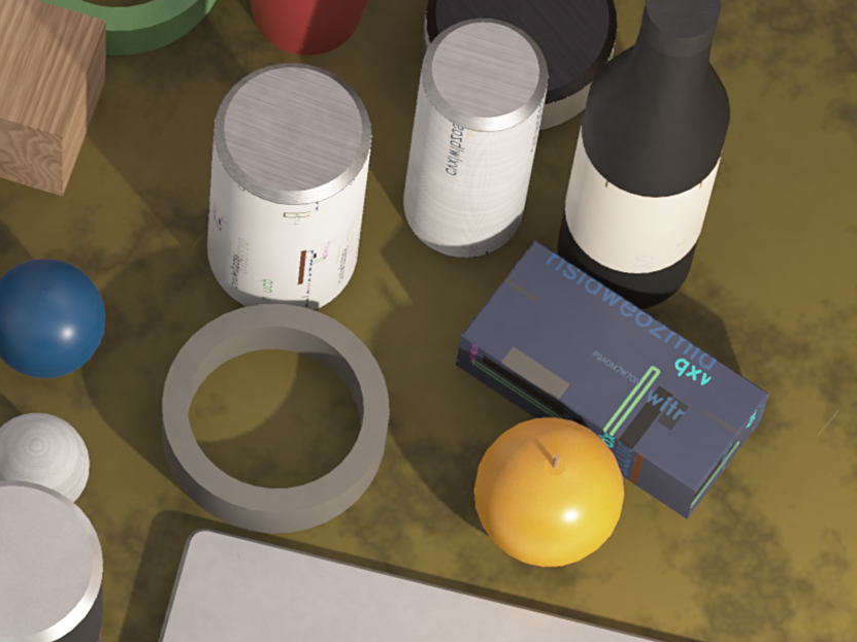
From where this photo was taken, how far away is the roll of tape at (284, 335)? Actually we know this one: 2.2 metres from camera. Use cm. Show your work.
Depth = 220.0 cm, as given
No estimate is needed, so the answer is 220.0 cm.
